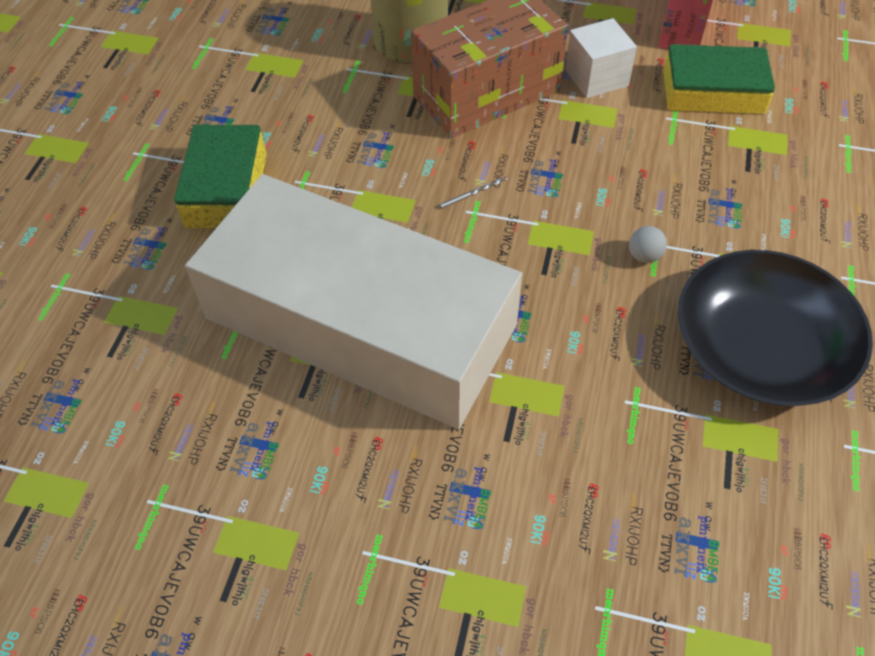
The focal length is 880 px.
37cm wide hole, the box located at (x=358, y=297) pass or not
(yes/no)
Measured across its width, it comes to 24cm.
yes

